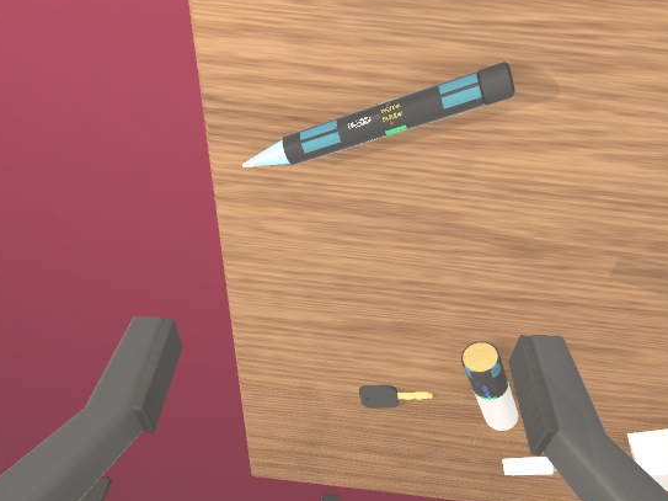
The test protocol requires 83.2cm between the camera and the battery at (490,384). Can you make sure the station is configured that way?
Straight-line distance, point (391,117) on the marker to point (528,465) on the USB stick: 31.9cm.
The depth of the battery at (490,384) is 27.9cm.
